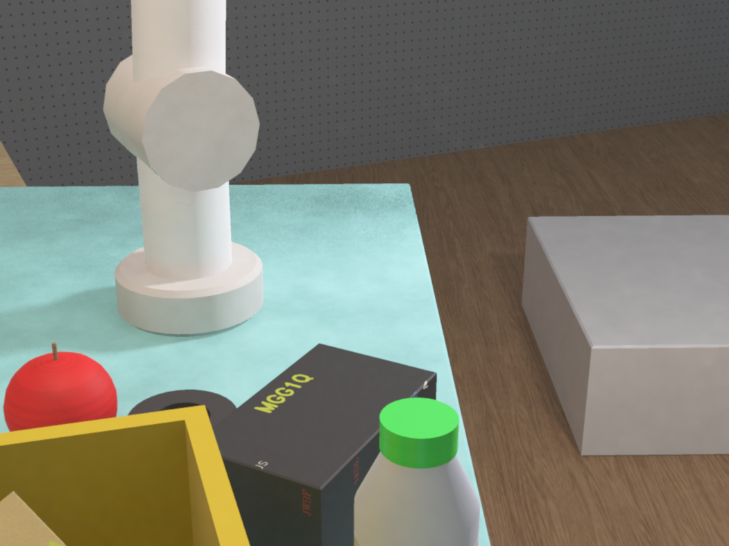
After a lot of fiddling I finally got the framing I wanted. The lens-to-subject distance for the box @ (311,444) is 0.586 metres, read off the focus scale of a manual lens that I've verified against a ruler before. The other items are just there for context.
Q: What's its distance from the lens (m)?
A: 0.586 metres
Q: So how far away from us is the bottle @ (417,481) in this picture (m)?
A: 0.485 metres
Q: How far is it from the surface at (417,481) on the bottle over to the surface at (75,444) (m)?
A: 0.153 metres
